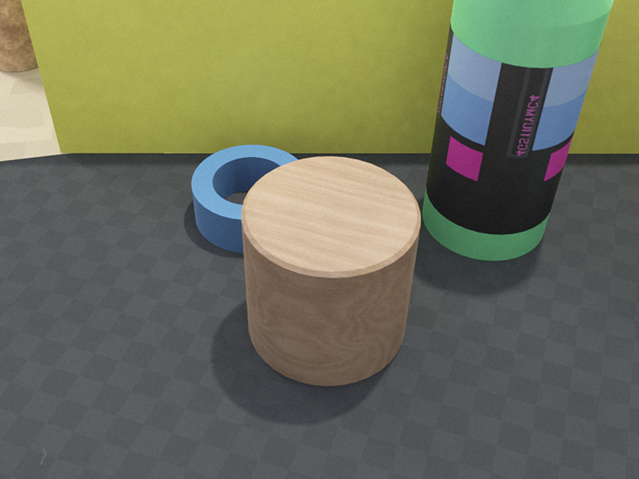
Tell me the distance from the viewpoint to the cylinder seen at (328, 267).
0.242 metres.
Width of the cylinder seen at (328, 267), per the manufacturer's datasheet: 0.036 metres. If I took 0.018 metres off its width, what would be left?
0.018 metres.
